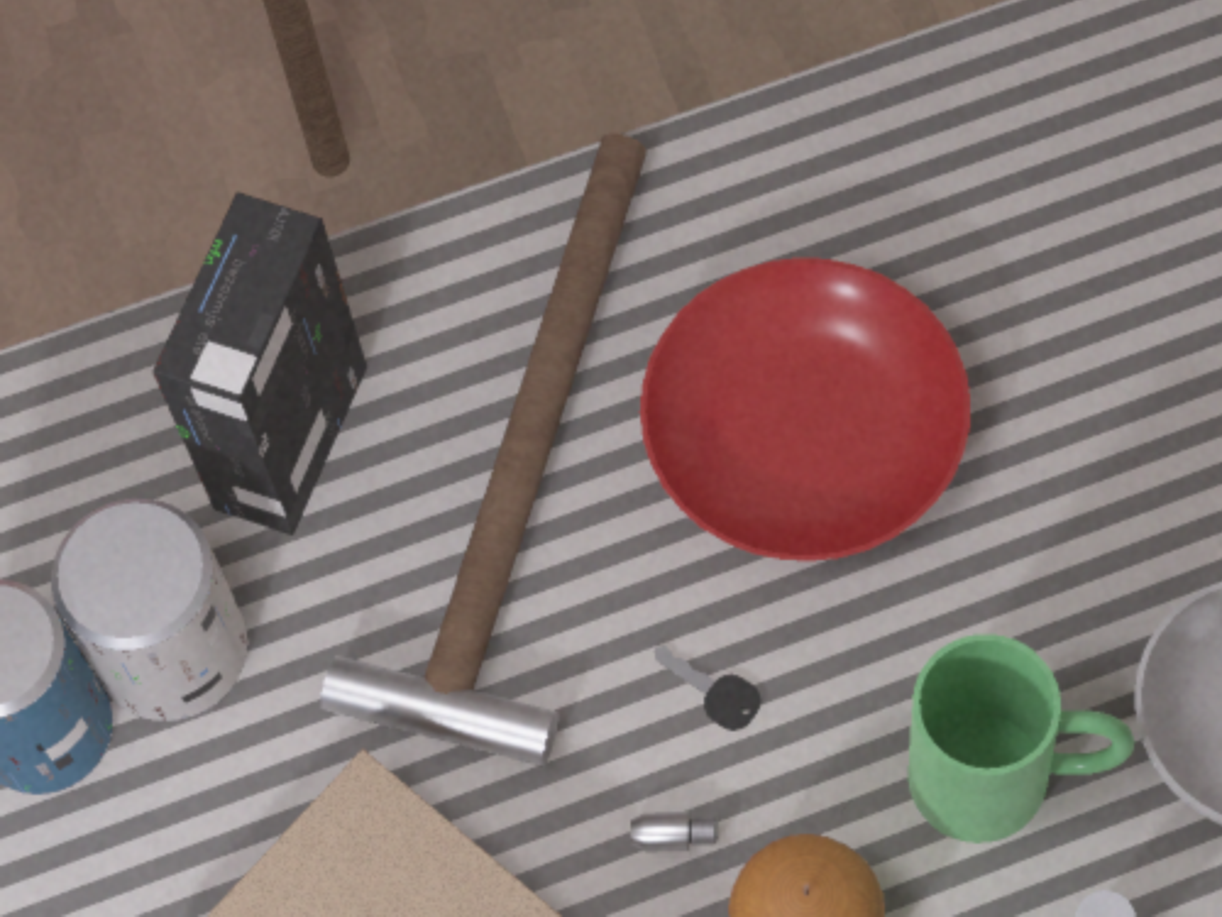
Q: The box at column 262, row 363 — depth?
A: 1.53 m
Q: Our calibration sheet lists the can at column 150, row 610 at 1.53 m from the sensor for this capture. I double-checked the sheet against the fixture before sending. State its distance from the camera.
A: 1.53 m
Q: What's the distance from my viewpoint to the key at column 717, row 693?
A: 1.62 m
